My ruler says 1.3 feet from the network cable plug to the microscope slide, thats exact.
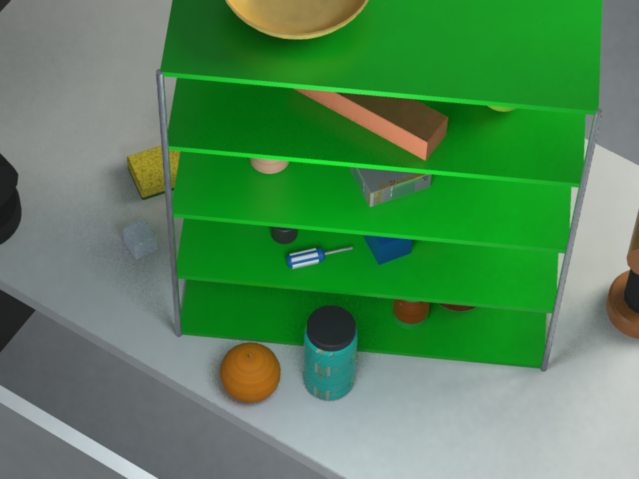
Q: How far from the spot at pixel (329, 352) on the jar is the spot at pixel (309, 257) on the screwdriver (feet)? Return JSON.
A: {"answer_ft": 0.4}
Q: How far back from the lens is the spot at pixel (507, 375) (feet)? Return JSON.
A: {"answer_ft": 9.7}
